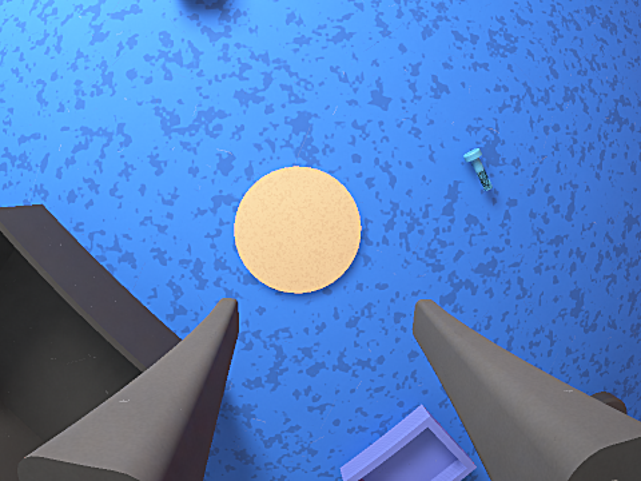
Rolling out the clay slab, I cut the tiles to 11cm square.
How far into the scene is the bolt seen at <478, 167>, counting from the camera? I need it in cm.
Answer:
32.7 cm.
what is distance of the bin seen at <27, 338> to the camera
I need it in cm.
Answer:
30.6 cm.
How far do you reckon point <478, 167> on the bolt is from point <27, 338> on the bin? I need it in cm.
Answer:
40.3 cm.
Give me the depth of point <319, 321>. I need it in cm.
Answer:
33.7 cm.
